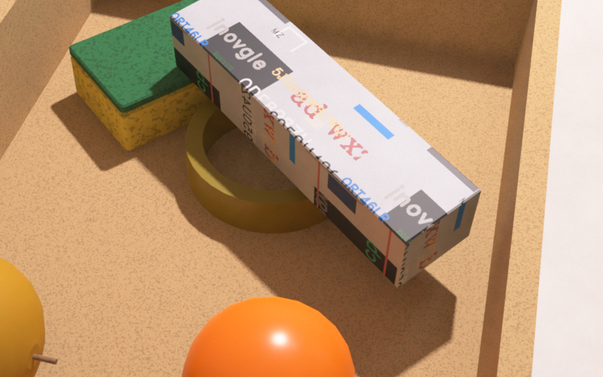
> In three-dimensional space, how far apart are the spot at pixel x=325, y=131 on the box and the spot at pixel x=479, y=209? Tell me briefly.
That's roughly 11.3 centimeters.
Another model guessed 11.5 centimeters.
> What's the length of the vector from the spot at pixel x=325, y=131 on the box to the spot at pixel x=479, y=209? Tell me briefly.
Close to 11.3 centimeters.
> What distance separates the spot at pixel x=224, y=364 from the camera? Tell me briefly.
About 37.2 centimeters from the camera.
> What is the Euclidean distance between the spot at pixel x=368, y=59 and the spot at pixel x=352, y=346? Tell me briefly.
Somewhere around 21.2 centimeters.
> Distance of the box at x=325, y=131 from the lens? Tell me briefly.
Roughly 46.4 centimeters from the viewpoint.
